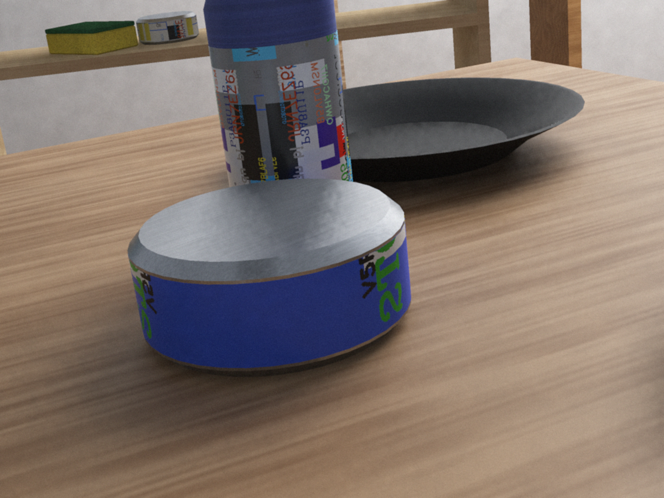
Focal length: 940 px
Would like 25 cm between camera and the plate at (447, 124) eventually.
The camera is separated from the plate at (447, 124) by 51 cm.
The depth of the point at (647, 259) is 31 cm.
